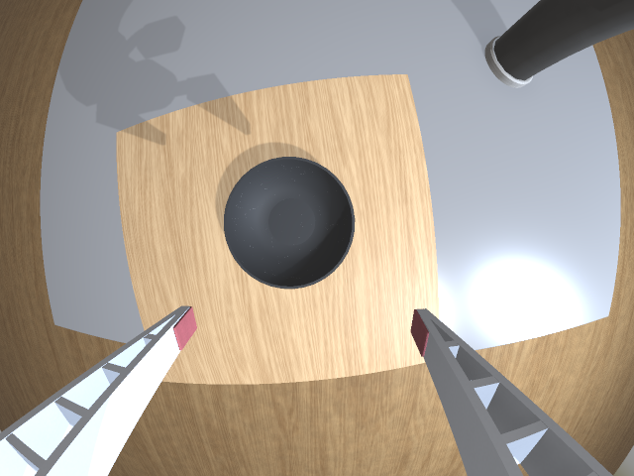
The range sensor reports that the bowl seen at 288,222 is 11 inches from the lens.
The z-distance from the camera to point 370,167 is 10.9 inches.
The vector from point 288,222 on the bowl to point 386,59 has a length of 8.4 inches.
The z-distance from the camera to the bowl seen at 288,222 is 11 inches.
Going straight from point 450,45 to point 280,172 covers 10.4 inches.
